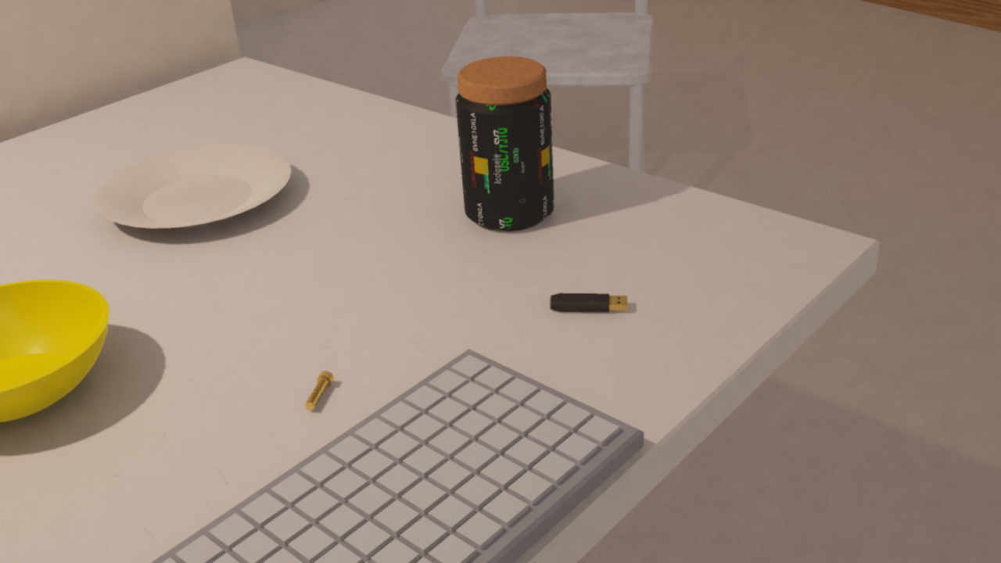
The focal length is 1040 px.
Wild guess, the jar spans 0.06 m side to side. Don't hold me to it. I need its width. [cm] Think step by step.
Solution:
Depth ≈ 76.3 cm
Edges: (459, 147), (551, 140)
Apparent size = √((551 − 459)² + (147 − 140)²) = 92 px
Real size = depth × apparent size ÷ focal length = 76.3 × 92 ÷ 1040 = 6.7 cm
